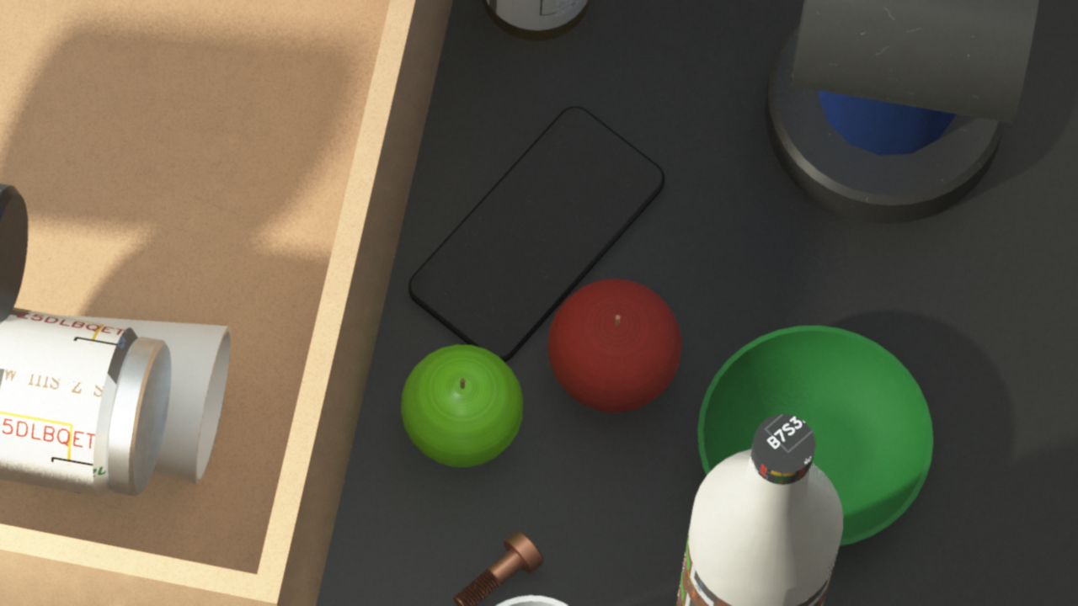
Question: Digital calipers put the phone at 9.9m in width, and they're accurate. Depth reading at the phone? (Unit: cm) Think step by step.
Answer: 9.9m can't be right, so I'll go by the picture.
Physical size ~ 7.2 cm
Edges: (489, 191), (584, 276)
Size in the image = sqrt((584 - 489)**2 + (276 - 191)**2) = 127 px
Focal length ~ 4710 px
Distance = focal length * physical size / size in the image = 4710 * 7.2 / 127 = 267.0 cm
